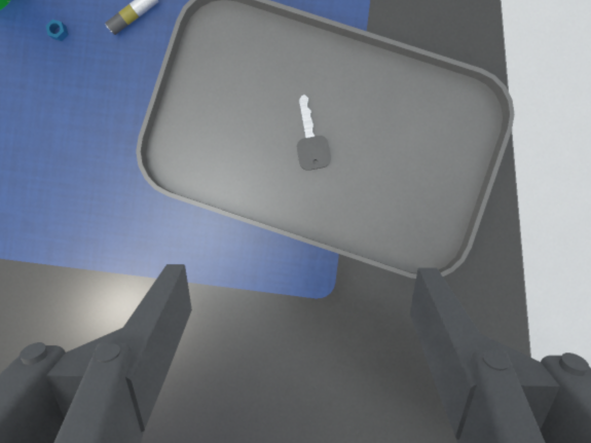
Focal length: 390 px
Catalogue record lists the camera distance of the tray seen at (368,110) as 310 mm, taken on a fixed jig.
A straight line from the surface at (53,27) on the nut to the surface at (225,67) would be 142 mm long.
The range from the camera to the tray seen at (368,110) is 310 mm.
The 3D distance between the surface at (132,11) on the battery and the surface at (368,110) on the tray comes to 199 mm.
